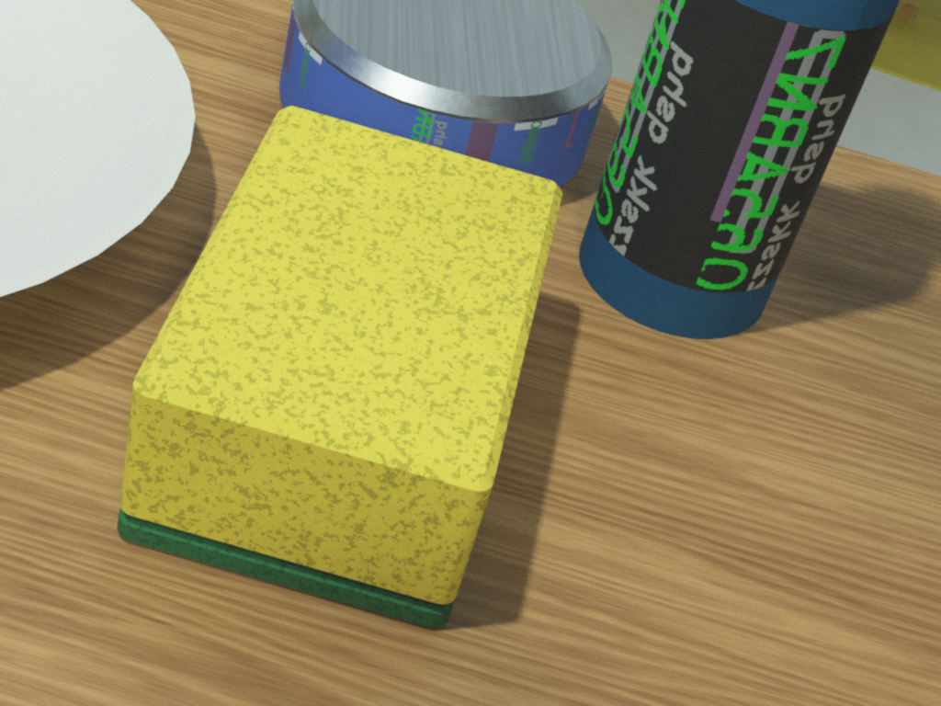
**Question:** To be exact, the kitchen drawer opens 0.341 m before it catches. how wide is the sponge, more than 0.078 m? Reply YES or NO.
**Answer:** NO

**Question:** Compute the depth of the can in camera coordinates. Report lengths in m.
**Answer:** roughly 0.39 m

